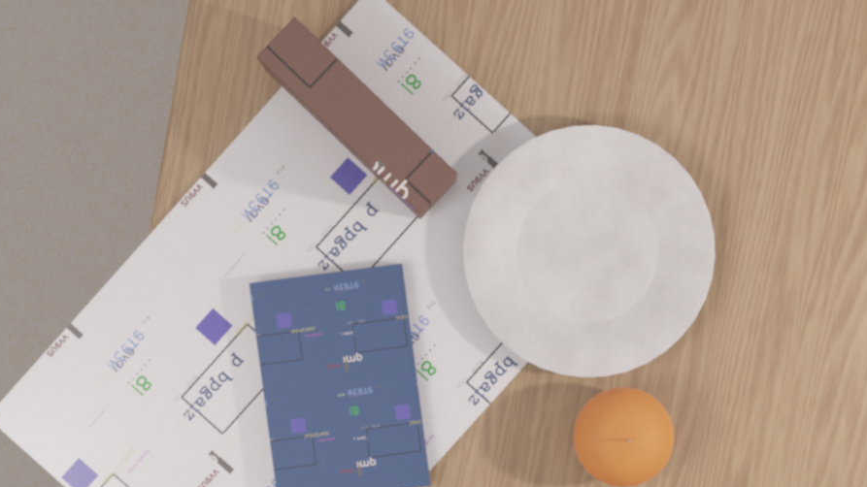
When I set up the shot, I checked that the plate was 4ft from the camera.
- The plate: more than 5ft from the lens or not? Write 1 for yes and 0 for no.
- 0
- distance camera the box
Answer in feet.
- 4ft
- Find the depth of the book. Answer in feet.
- 4ft
